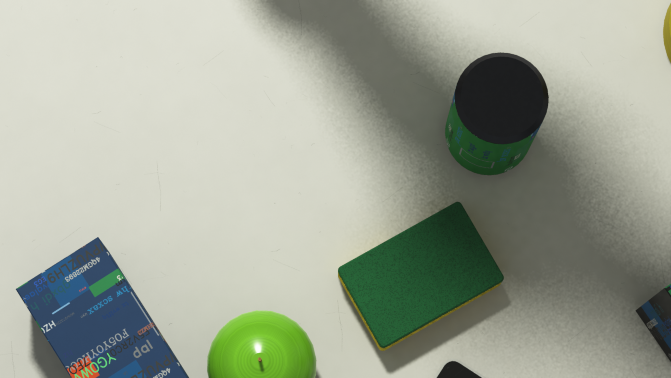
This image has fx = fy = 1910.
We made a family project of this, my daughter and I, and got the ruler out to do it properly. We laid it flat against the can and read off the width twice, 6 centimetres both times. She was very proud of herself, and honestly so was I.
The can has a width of 6 centimetres.
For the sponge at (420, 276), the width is 7 centimetres.
